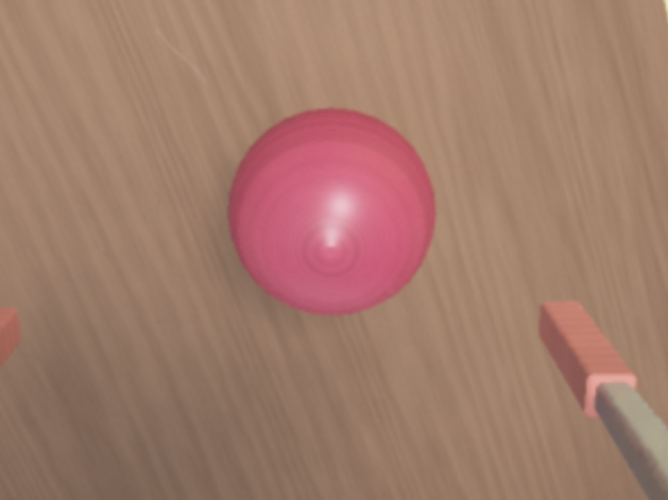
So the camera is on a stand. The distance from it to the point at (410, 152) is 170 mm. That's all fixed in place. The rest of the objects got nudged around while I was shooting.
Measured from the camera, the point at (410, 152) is 170 mm away.
